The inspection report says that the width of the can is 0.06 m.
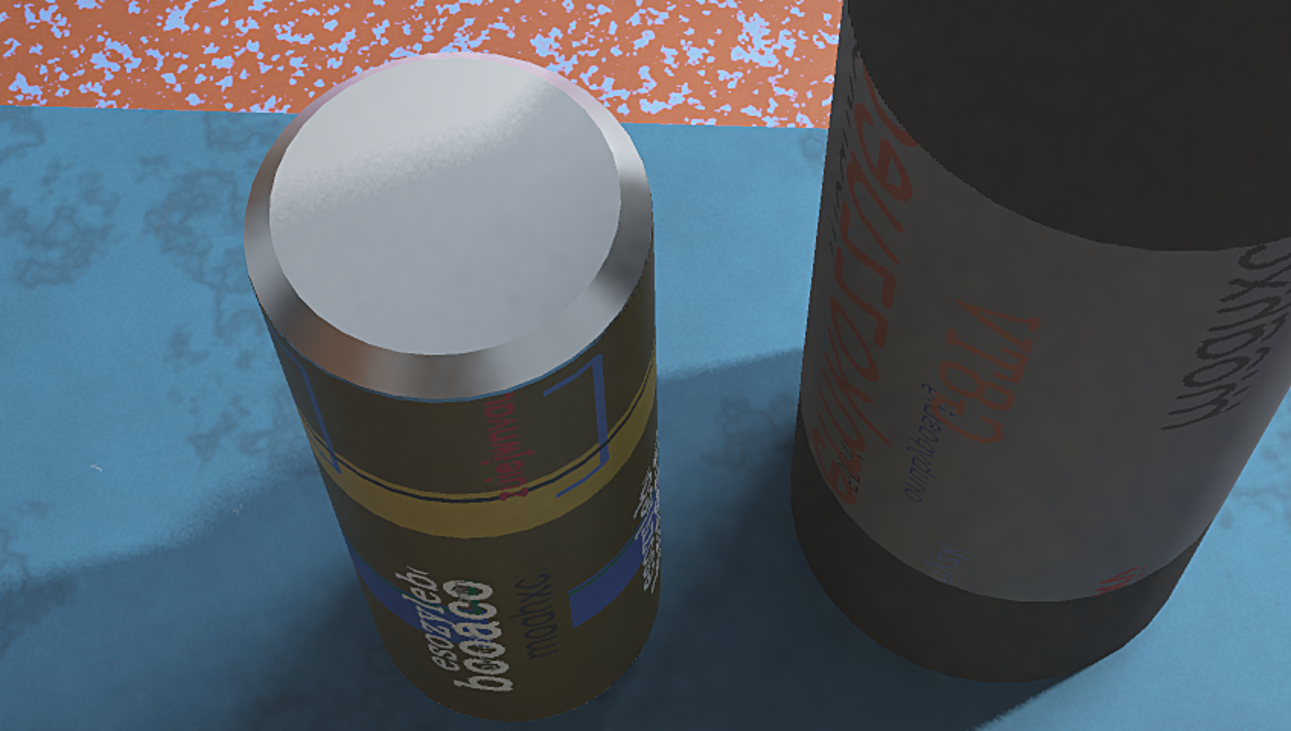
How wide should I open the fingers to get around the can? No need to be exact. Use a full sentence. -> For the can, the width is 0.06 m.
